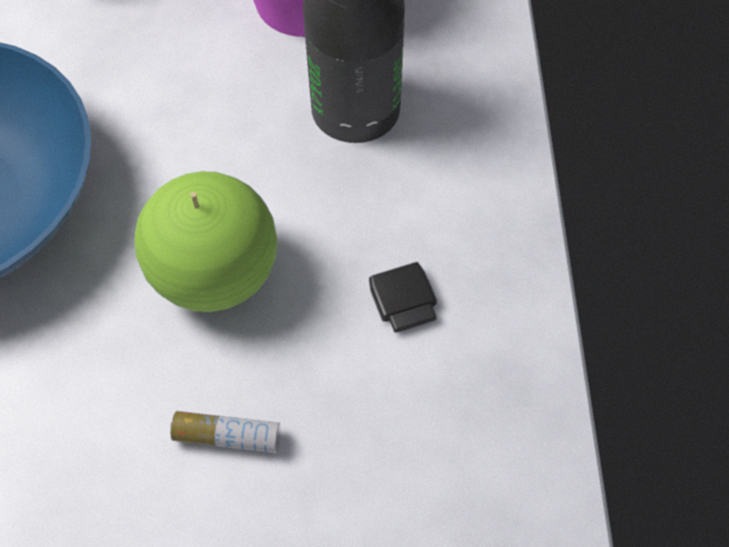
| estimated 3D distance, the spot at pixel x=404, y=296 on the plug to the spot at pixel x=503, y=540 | 12.8 cm. |
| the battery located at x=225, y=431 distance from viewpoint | 45.7 cm. |
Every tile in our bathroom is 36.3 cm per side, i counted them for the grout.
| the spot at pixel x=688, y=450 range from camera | 129.9 cm. |
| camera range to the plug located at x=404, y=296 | 49.7 cm. |
